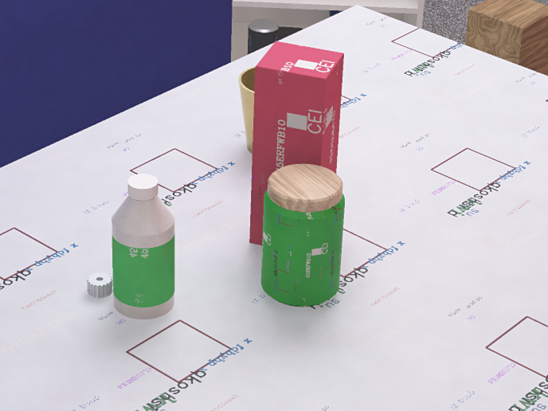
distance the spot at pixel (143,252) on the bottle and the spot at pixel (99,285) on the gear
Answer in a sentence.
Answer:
Taking depth into account, the spot at pixel (143,252) on the bottle and the spot at pixel (99,285) on the gear are 0.09m apart.
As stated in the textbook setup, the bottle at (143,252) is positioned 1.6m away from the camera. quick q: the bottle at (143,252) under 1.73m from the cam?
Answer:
yes
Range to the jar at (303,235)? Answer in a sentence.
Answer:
The camera sees the jar at (303,235) at a depth of 1.62m.
